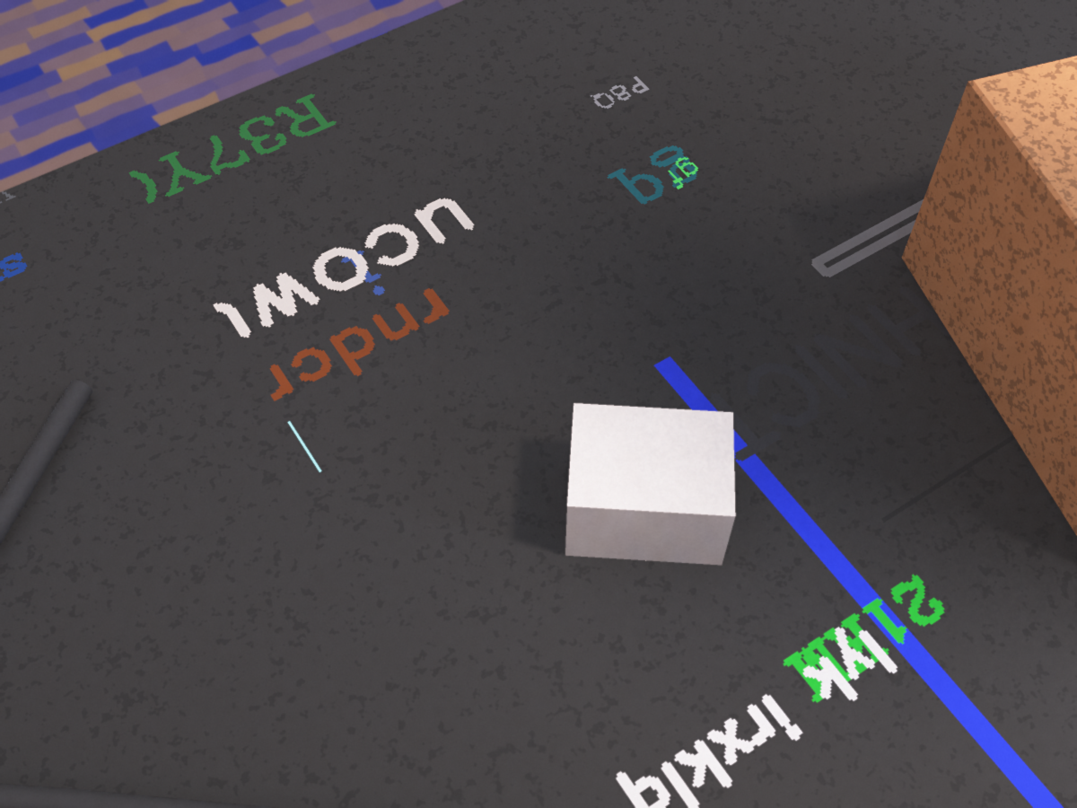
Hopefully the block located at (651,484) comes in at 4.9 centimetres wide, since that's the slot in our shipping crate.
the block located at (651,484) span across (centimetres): 3.8
